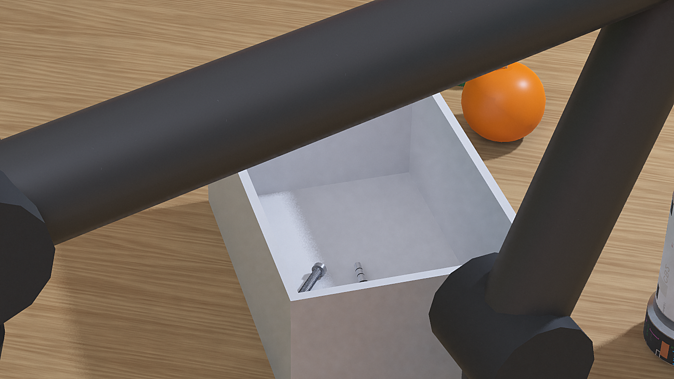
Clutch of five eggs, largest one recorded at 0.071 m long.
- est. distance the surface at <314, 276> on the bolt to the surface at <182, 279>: 0.115 m
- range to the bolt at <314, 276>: 1.374 m
